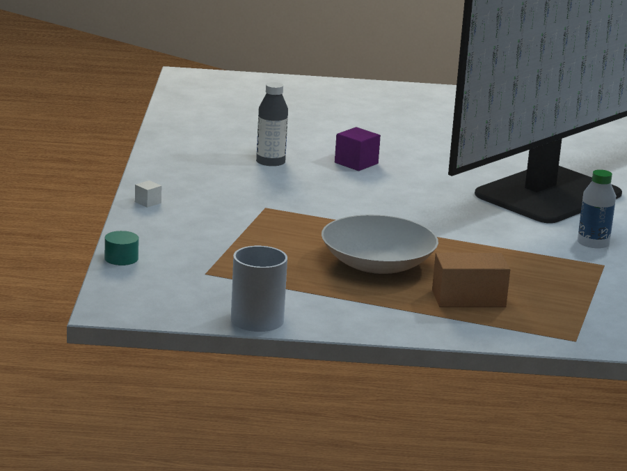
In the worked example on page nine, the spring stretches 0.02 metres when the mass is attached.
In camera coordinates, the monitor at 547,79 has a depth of 2.81 metres.
